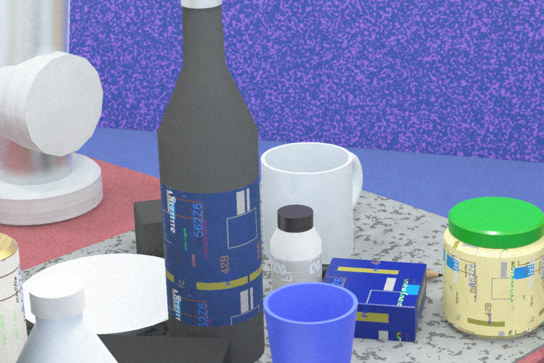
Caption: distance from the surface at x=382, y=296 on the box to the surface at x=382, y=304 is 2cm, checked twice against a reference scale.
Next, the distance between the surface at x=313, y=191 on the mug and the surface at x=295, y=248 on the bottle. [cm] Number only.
13.7
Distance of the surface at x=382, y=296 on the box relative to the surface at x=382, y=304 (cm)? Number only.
2
